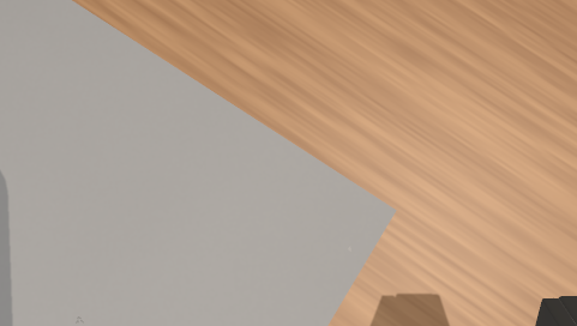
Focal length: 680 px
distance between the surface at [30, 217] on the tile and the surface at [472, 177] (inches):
3
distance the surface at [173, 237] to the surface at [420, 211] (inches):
2
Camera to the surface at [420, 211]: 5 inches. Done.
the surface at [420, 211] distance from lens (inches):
5
